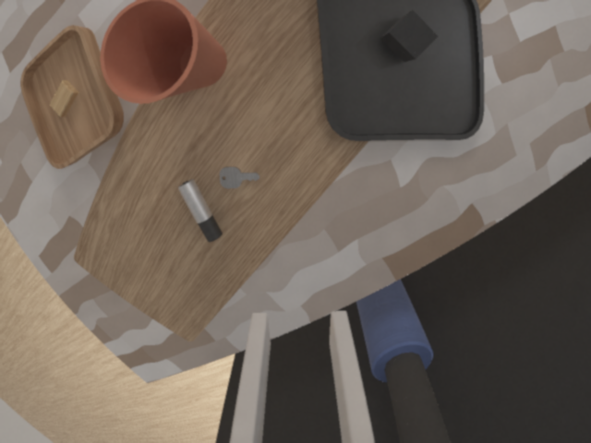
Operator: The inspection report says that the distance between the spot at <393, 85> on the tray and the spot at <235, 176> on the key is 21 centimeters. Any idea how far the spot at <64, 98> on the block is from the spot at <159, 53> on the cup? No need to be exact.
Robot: 17 centimeters
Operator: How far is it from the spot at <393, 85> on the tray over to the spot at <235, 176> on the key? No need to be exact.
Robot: 21 centimeters
